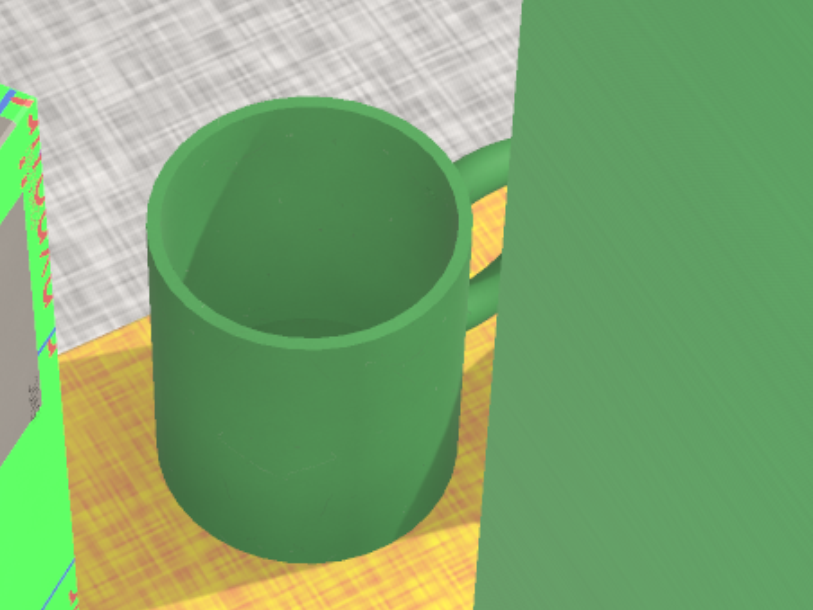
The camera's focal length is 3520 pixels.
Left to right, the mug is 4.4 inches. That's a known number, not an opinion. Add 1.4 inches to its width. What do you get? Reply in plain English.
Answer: That comes to 5.8 inches.
